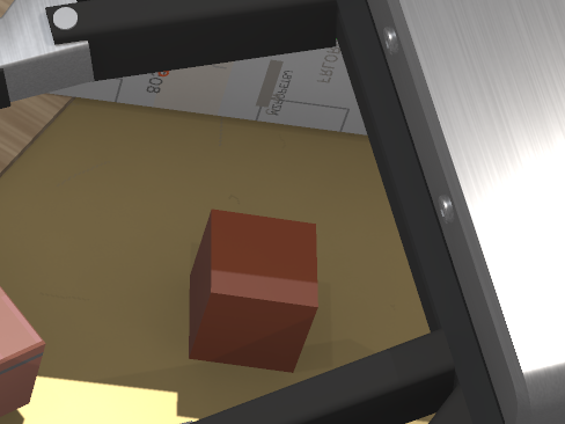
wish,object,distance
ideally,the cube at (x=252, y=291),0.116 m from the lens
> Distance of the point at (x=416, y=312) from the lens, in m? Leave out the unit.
0.872
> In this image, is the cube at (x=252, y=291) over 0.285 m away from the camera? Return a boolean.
true
